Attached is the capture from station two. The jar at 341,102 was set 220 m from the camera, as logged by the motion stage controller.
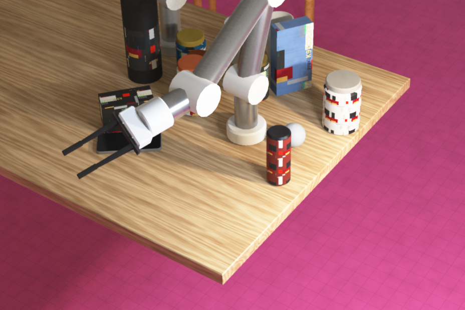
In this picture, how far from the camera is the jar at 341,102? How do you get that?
220 m can't be right, so I'll go by the picture.
Physical size: about 8.5 cm
Endpoints: (323, 101), (360, 103)
Apparent size = sqrt((360 - 323)^2 + (103 - 101)^2) = 37 px
Focal length: about 970 px
Distance from the camera = focal length * physical size / apparent size = 970 * 8.5 / 37 = 222.8 cm
